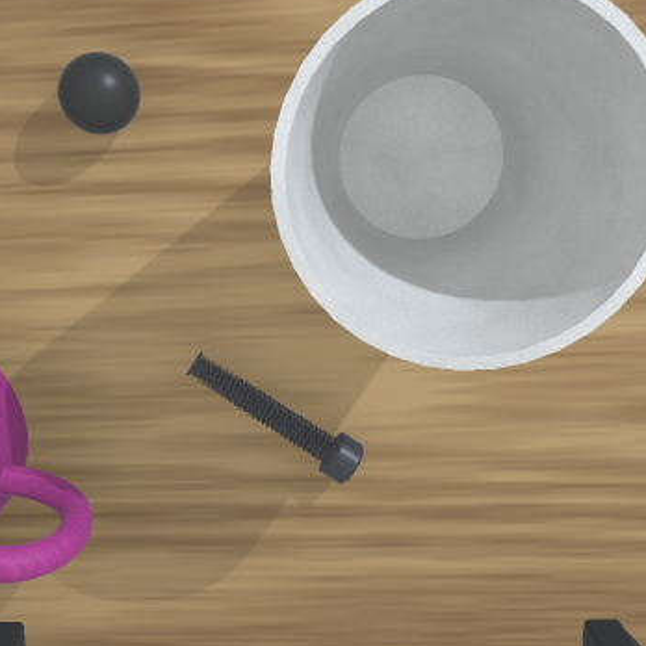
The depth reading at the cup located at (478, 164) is 23.8 cm.
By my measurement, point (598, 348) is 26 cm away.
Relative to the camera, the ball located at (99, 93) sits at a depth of 21.5 cm.
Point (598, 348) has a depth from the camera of 26 cm.
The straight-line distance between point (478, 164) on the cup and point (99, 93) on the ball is 12.1 cm.
